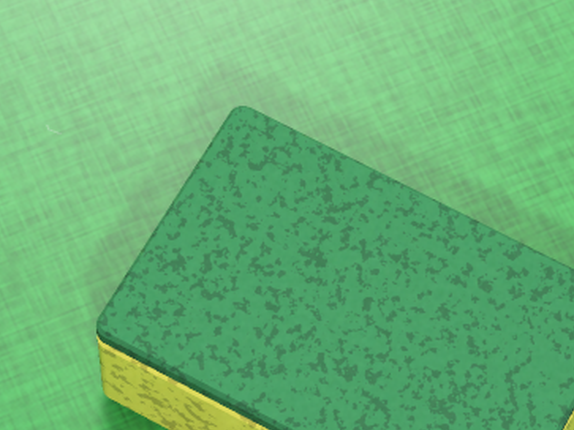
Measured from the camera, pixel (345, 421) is 66.3cm away.
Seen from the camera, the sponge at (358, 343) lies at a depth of 67.2cm.
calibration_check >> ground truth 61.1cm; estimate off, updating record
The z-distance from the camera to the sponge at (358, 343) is 61.1cm.
